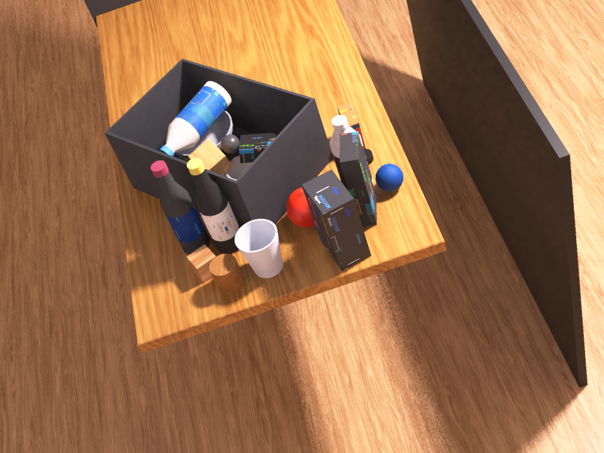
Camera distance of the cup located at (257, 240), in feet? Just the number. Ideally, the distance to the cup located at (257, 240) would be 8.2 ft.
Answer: 6.5
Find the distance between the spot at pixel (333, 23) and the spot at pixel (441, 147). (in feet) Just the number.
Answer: 2.2
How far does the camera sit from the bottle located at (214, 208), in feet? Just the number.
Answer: 6.4
